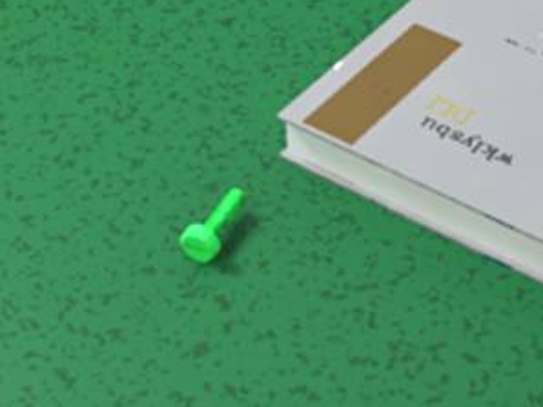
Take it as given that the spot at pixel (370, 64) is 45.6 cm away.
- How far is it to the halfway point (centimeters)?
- 22.8 cm
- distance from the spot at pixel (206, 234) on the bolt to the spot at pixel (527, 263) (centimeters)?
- 8.1 cm
